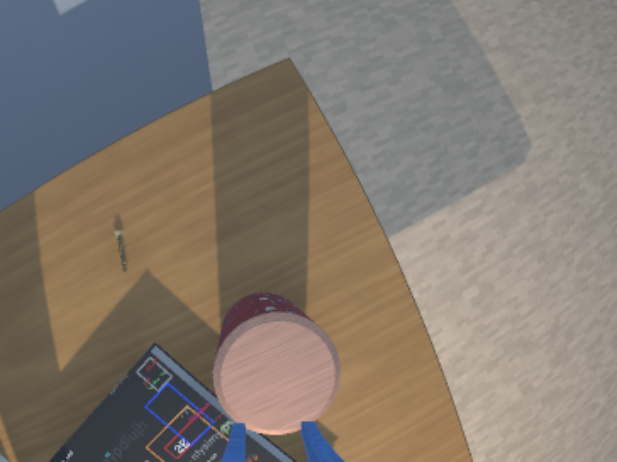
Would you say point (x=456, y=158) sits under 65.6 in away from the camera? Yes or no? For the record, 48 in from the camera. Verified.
Yes

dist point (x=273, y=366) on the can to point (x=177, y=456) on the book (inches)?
5.6 in

